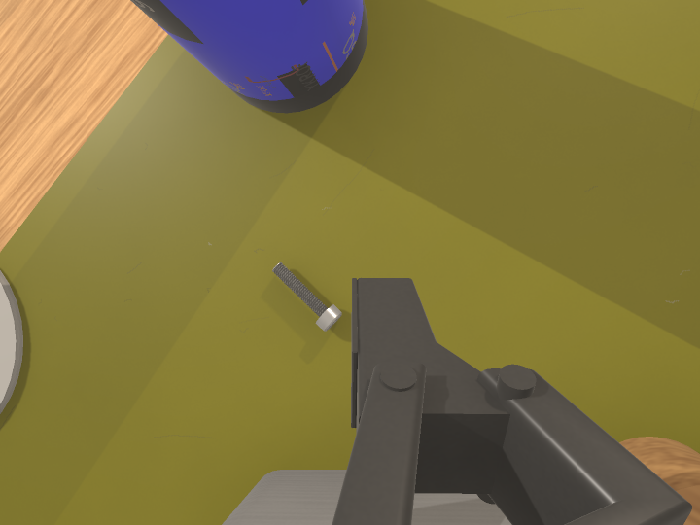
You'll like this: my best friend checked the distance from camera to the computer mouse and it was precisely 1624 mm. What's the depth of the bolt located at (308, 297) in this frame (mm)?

That's 193 mm.

